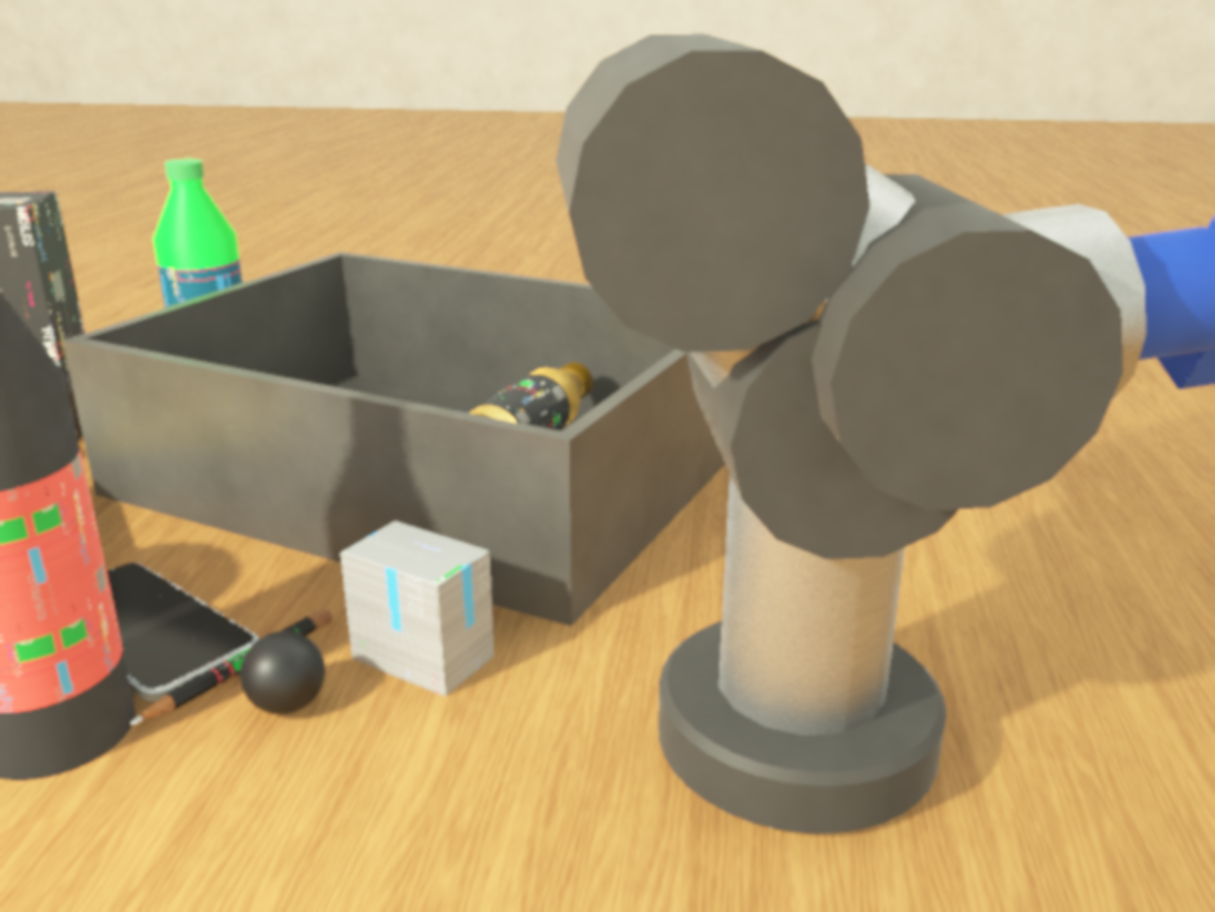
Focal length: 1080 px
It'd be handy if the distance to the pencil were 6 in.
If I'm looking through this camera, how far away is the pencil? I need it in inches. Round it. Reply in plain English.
The range from the camera to the pencil is 23 in.
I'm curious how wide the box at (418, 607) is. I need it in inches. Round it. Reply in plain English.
Measured across, the box at (418, 607) comes to 3 in.
